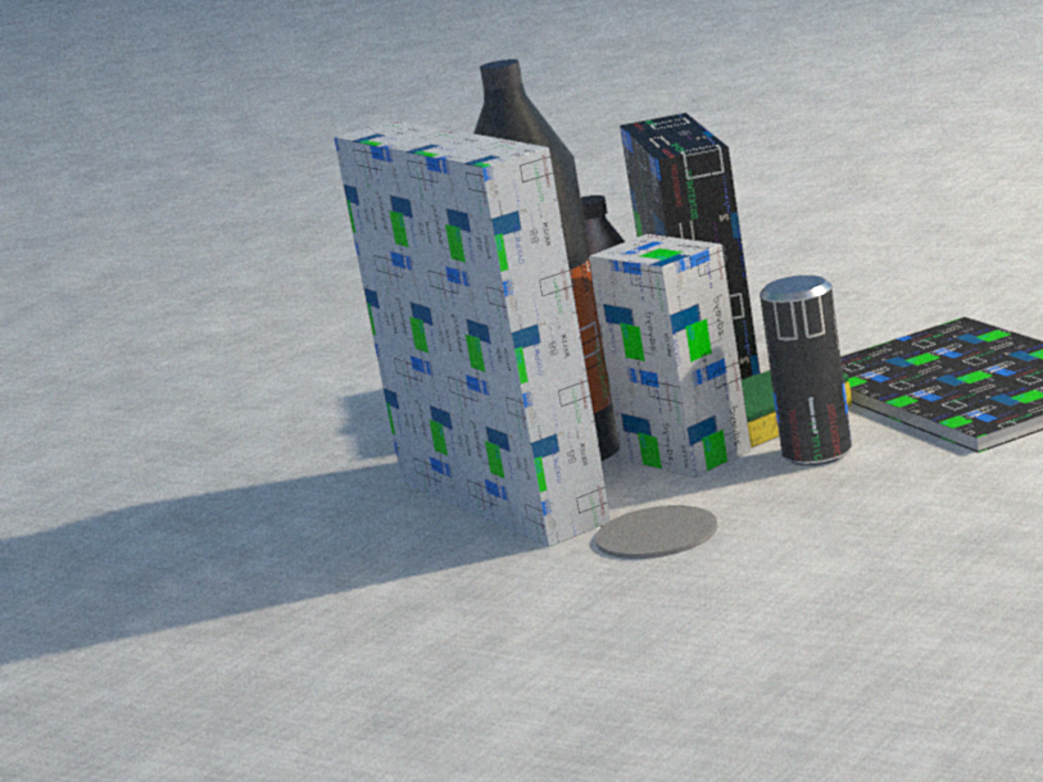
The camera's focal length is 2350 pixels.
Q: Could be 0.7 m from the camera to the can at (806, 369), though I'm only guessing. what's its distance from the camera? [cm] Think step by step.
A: Actual size ~ 14.1 cm
Opposite edges: (793, 275), (818, 465)
Size in pixels = sqrt((818 - 793)**2 + (465 - 275)**2) = 192 px
Depth = focal length * actual size / size in pixels = 2350 * 14.1 / 192 = 172.6 cm
